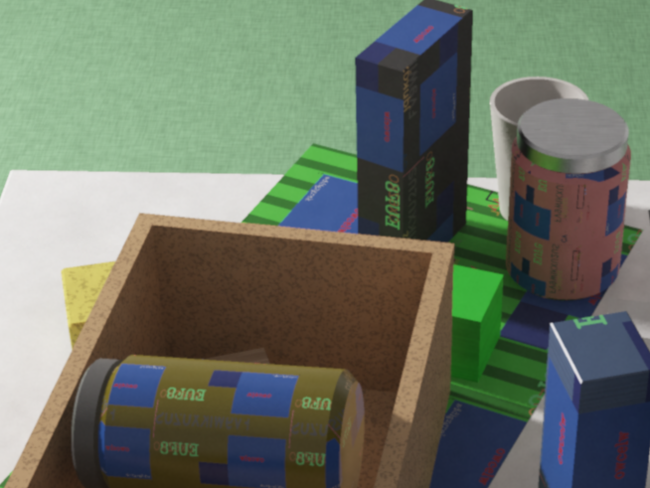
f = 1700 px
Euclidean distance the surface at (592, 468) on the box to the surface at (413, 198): 338mm
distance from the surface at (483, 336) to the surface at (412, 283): 81mm
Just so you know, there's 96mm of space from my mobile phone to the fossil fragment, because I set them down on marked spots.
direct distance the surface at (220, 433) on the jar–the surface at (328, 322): 219mm
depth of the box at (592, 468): 868mm
